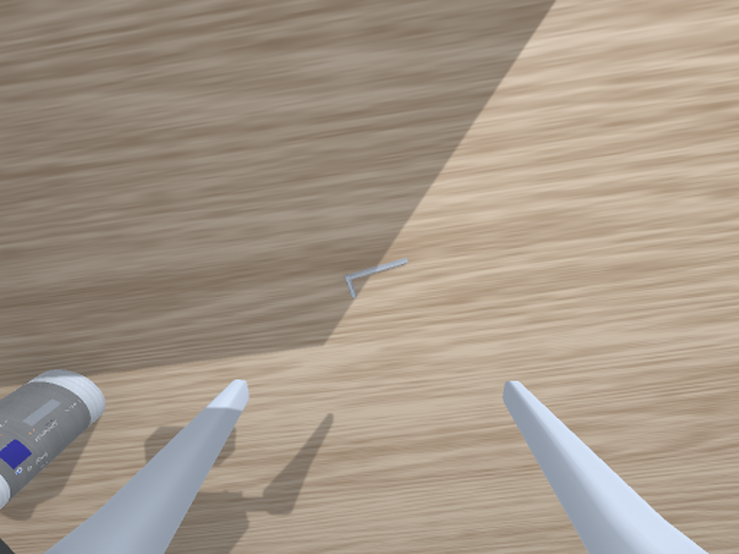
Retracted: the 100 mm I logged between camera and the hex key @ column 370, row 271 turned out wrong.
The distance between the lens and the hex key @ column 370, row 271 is 214 mm.
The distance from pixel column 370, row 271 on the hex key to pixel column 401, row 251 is 28 mm.
